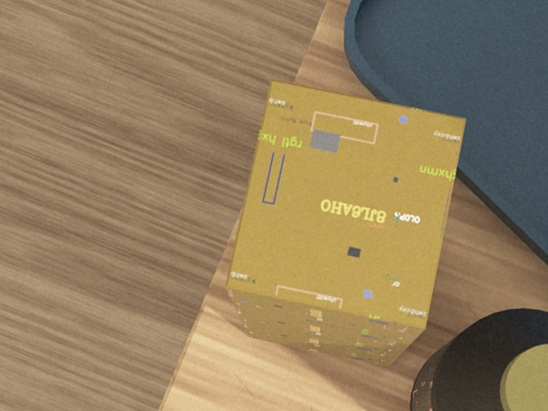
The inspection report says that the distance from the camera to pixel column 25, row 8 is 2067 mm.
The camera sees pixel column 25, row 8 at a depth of 2067 mm.
